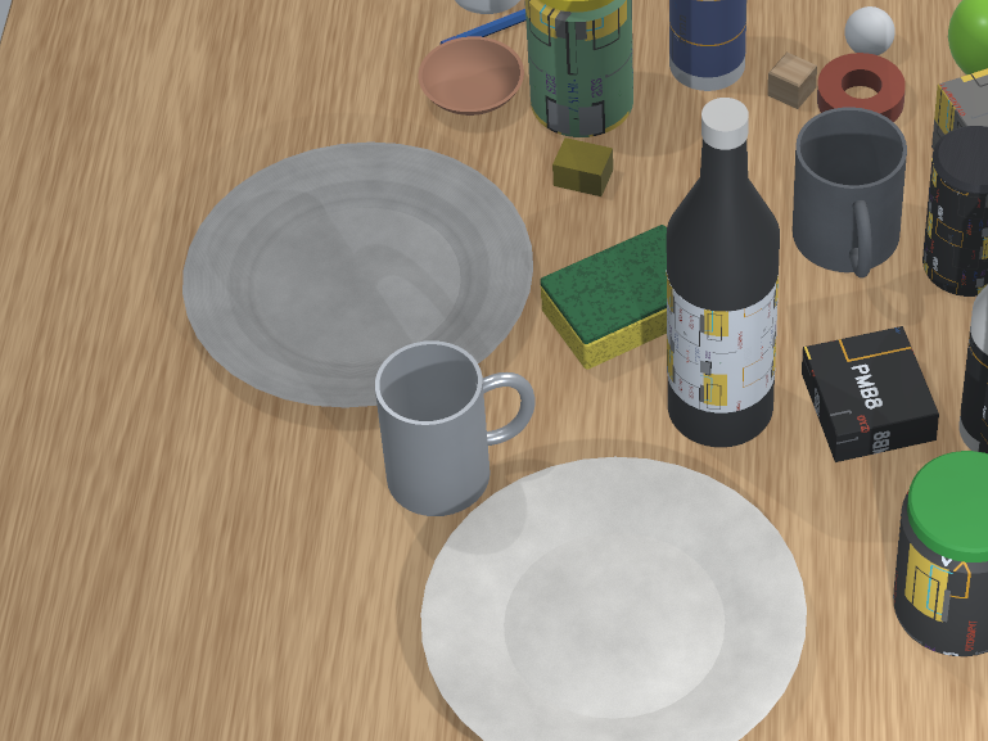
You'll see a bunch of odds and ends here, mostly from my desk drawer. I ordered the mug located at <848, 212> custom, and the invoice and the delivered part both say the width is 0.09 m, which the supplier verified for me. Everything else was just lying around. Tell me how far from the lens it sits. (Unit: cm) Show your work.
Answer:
Actual span = 9.0 cm (given)
Edge pixels: (795, 187), (902, 196)
Span in pixels = √((902 - 795)² + (196 - 187)²) = 107 px
Focal length ≈ 2890 px
Depth = focal length × actual span / span in pixels = 2890 × 9.0 / 107 = 243.1 cm
